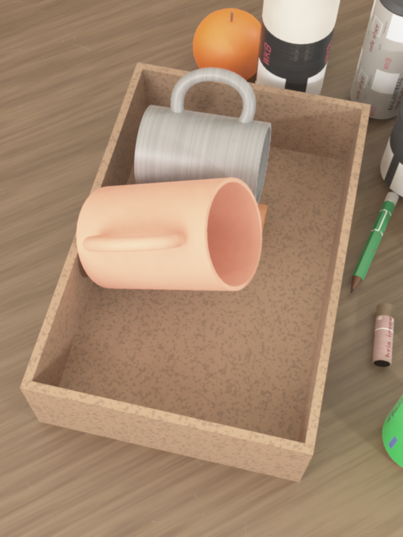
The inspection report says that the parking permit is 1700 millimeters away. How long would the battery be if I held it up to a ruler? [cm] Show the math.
Distance from the camera ≈ 61.7 cm
Edges: (381, 366), (386, 303)
Apparent span = √((386 − 381)² + (366 − 303)²) = 63 px
Focal length ≈ 780 px
True span = distance from the camera × apparent span ÷ focal length = 61.7 × 63 ÷ 780 = 5.0 cm
